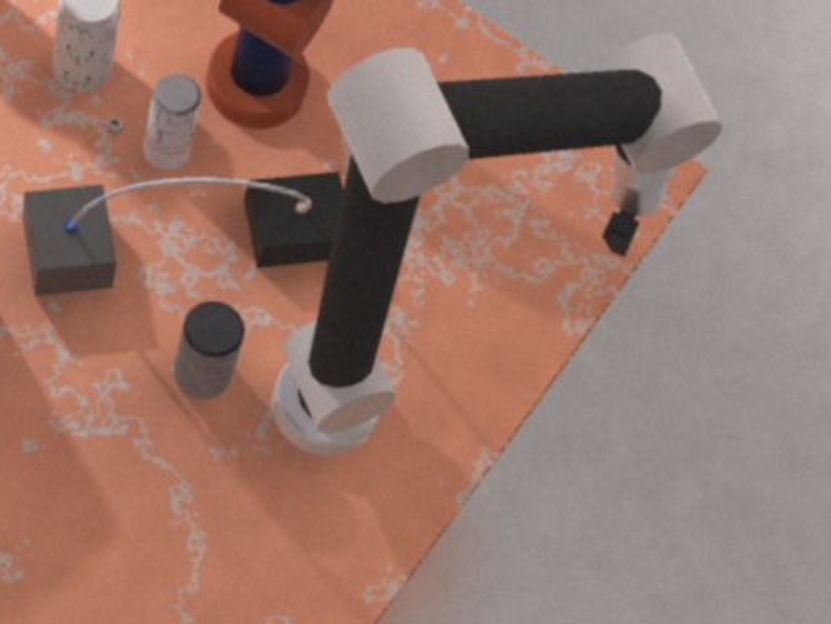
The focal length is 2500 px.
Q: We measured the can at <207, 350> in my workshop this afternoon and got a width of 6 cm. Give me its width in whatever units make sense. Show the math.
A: Real size ≈ 6.0 cm (from the question)
Answer: 6.0 cm
